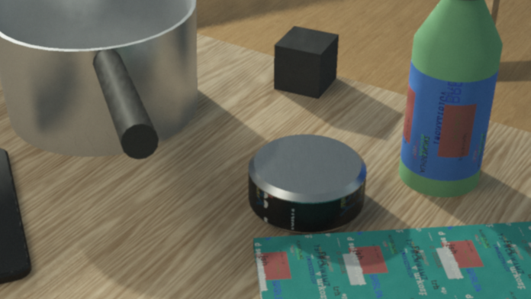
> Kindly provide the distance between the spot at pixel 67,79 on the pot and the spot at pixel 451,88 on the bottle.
I'd say 28.2 centimeters.
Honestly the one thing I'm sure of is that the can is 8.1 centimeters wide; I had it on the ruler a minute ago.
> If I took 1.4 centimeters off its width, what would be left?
It works out to 6.7 centimeters.
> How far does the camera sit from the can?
That's 58.3 centimeters.
